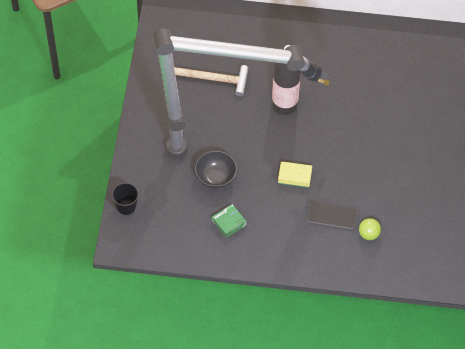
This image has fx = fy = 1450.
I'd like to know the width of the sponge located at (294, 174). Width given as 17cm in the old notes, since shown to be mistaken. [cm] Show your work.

Distance ≈ 467.9 cm
Opposite edges: (279, 172), (310, 176)
Span in pixels = sqrt((310 - 279)^2 + (176 - 172)^2) = 31 px
True span = distance * span in pixels / focal length = 467.9 * 31 / 1450 = 10.0 cm
